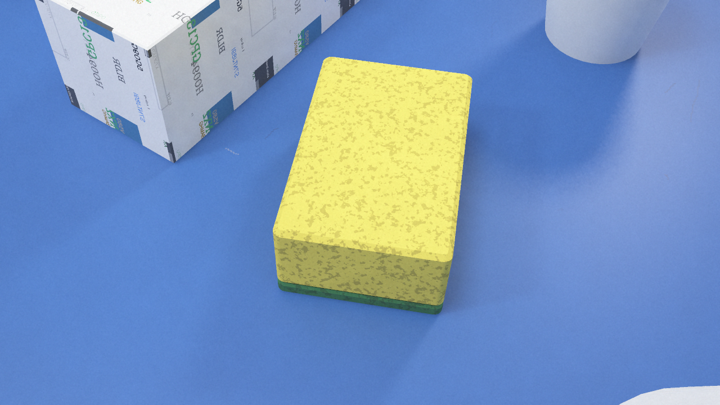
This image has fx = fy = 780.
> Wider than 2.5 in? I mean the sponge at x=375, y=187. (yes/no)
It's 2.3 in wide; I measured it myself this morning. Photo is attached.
no
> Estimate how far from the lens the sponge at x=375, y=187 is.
10.4 in
